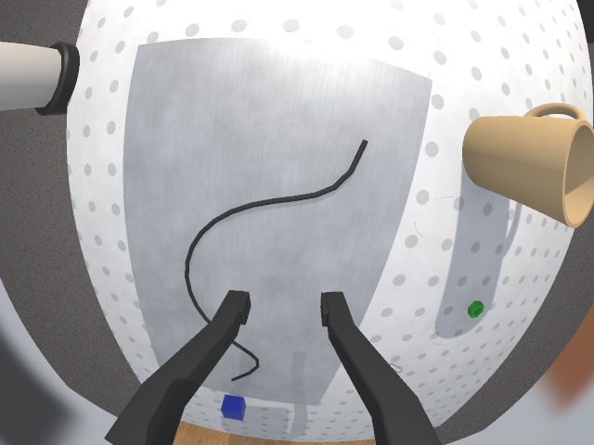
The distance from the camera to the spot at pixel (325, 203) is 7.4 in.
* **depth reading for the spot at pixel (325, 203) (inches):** 7.4
